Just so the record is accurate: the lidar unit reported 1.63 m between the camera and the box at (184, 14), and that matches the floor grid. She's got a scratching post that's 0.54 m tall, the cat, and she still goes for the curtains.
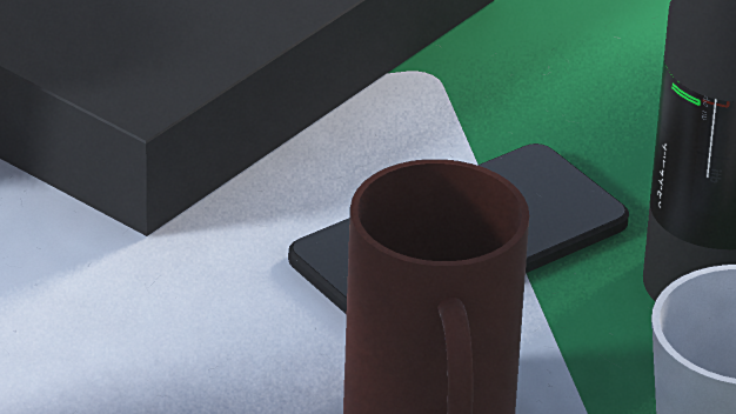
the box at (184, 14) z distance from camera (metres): 1.63
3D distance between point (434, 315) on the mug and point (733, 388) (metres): 0.12
